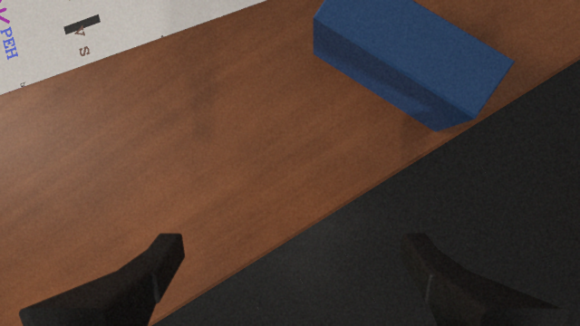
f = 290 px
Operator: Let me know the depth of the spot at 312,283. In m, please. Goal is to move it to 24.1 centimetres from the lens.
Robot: Relative to the camera, the spot at 312,283 sits at a depth of 1.005 metres.
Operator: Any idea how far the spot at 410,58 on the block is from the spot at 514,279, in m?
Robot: A straight line from the spot at 410,58 on the block to the spot at 514,279 would be 1.168 metres long.
